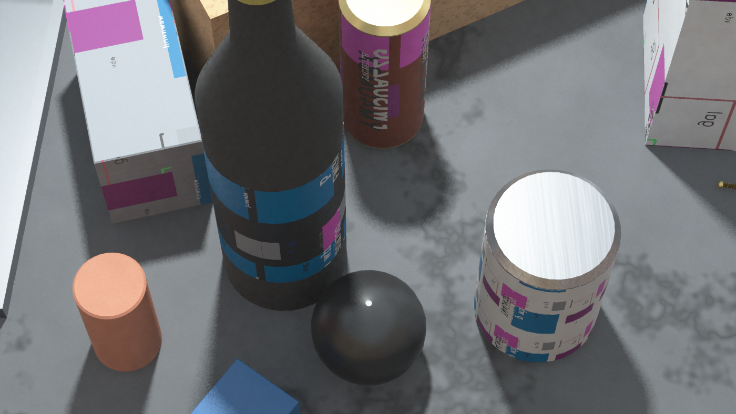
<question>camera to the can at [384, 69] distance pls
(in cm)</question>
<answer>about 92.1 cm</answer>
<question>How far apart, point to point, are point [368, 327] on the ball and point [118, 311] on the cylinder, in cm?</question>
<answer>about 13.9 cm</answer>
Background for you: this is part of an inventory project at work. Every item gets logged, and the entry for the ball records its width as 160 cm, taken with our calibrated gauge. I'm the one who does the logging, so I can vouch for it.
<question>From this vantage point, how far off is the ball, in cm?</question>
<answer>about 87.9 cm</answer>
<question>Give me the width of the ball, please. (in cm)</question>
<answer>It looks closer to 6.5 cm, so I'd double-check that 160 cm.</answer>
